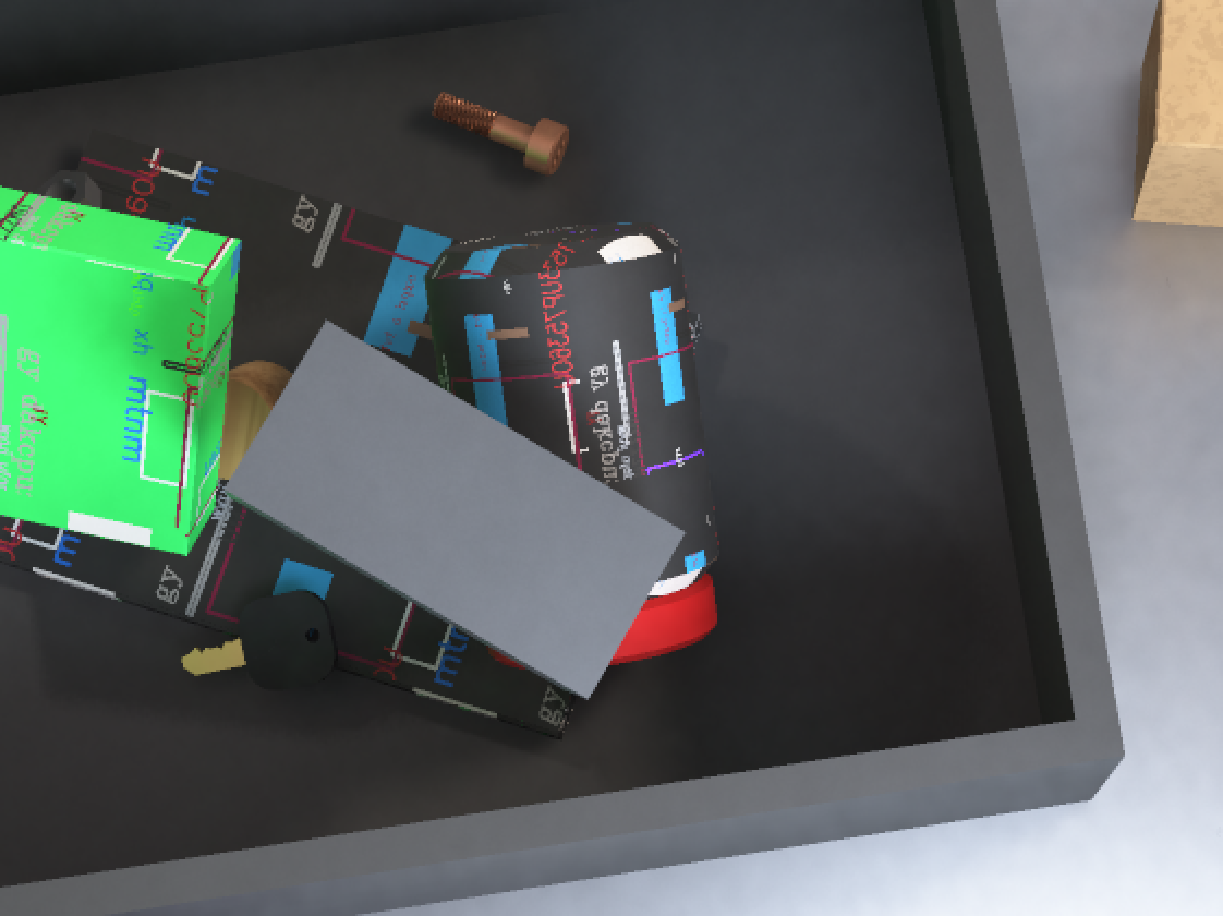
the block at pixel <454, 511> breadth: 4.5 centimeters
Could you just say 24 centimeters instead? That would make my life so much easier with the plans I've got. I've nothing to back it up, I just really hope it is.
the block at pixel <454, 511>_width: 4.5 centimeters
